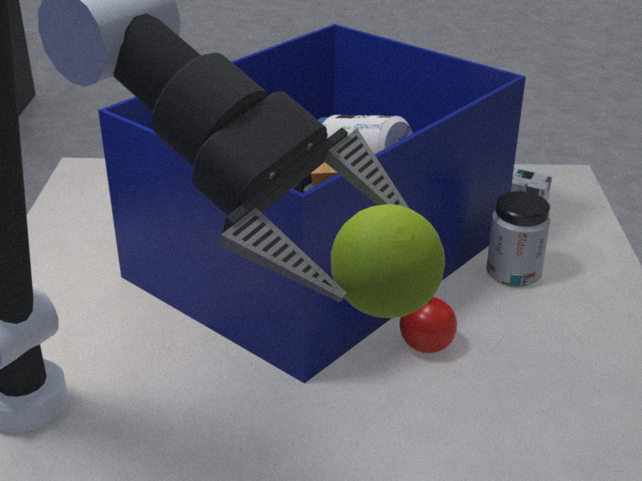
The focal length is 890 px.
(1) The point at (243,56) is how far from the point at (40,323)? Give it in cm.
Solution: about 313 centimeters
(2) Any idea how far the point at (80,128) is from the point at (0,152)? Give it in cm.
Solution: about 258 centimeters
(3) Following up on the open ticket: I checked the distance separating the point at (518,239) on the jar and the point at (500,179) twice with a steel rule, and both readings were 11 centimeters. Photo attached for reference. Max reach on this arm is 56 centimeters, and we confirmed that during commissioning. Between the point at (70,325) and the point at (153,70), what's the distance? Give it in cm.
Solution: about 54 centimeters
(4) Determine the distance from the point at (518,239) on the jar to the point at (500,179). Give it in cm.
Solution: 11 centimeters
